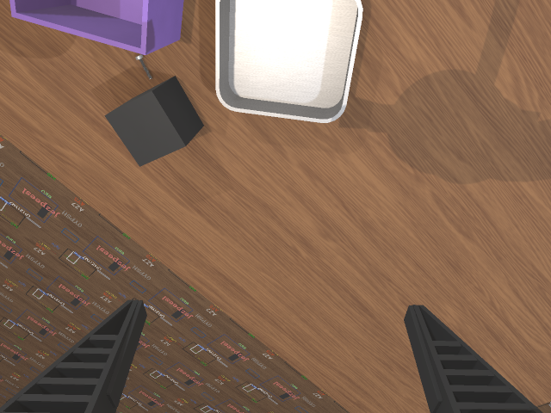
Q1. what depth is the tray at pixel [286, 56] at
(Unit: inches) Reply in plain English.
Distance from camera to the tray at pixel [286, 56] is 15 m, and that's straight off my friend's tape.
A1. It looks closer to 15.3 inches, so I'd double-check that 15 m.

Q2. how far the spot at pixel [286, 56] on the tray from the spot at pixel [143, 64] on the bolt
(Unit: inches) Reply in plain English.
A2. Roughly 6 inches in a straight line.

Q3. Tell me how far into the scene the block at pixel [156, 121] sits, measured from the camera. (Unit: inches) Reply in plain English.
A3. The block at pixel [156, 121] sits about 15.2 inches away.

